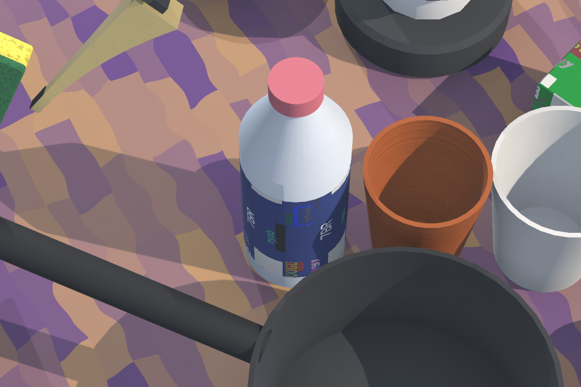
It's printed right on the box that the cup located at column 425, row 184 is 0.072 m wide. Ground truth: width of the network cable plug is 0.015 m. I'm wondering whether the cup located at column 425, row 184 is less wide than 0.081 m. Yes.
